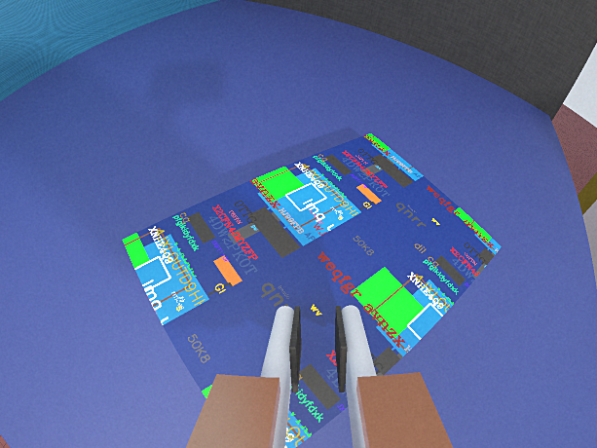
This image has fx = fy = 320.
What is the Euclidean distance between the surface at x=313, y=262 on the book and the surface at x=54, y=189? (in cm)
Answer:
Straight-line distance, the surface at x=313, y=262 on the book to the surface at x=54, y=189: 22.7 centimeters.
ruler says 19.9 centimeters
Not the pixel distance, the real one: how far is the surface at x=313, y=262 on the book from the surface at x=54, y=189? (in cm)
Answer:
Taking depth into account, the surface at x=313, y=262 on the book and the surface at x=54, y=189 are 19.9 centimeters apart.
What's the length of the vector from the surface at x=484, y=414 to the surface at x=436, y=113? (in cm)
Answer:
The Euclidean distance from the surface at x=484, y=414 to the surface at x=436, y=113 measures 30.3 centimeters.
